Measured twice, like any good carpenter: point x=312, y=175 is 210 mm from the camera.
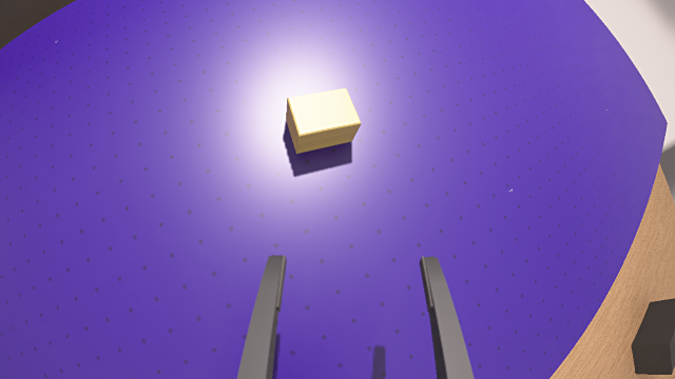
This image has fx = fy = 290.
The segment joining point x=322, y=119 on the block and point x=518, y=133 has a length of 218 mm.
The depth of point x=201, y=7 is 247 mm.
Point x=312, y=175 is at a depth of 210 mm.
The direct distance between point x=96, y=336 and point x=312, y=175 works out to 202 mm.
